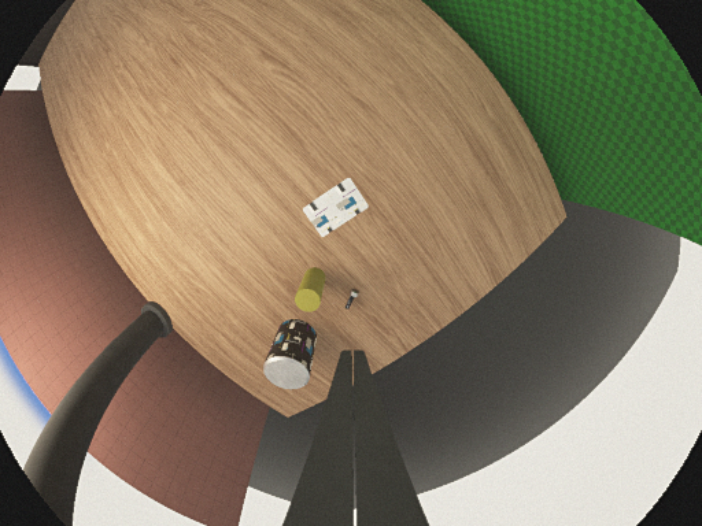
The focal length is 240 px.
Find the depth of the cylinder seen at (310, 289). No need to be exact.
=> Estimated at 31 centimetres.
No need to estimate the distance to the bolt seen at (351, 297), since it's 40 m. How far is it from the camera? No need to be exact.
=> About 40 centimetres, going by the photo. Is 40 m a typo?
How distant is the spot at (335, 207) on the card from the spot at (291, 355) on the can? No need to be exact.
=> About 23 centimetres, straight-line.
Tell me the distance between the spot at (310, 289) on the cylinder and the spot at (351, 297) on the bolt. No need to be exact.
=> 10 centimetres or so.
